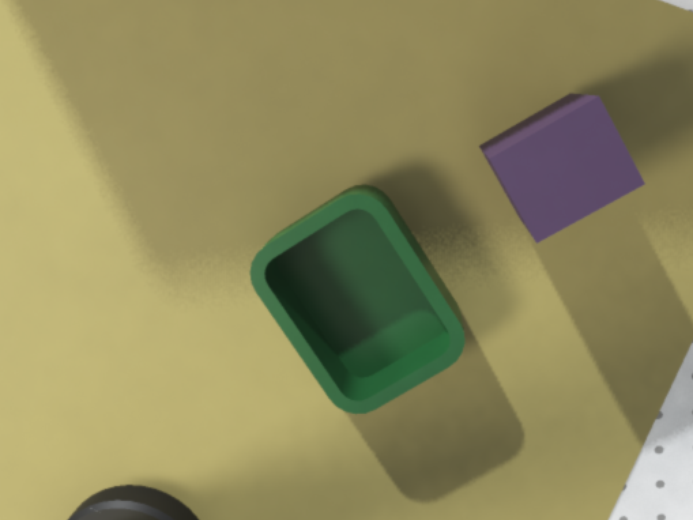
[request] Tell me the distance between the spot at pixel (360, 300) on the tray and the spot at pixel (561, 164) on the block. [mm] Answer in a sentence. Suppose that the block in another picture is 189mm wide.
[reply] The Euclidean distance from the spot at pixel (360, 300) on the tray to the spot at pixel (561, 164) on the block measures 137mm.
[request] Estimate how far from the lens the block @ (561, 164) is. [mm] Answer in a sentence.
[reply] The camera sees the block @ (561, 164) at a depth of 323mm.
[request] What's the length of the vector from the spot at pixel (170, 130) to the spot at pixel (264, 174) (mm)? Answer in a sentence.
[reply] As the crow flies, the spot at pixel (170, 130) to the spot at pixel (264, 174) is 54mm.
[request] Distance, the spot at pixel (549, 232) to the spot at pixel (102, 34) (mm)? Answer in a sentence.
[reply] The spot at pixel (549, 232) and the spot at pixel (102, 34) are 245mm apart.
